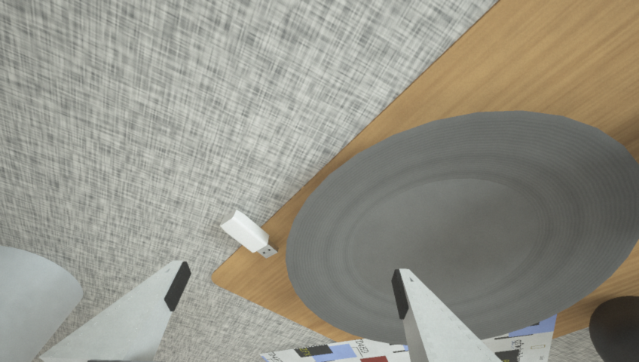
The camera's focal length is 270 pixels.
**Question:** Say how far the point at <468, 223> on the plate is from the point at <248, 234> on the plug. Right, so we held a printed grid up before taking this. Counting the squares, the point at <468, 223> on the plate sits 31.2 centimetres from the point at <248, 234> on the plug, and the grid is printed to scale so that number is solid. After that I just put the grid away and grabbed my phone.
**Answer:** 31.2 centimetres

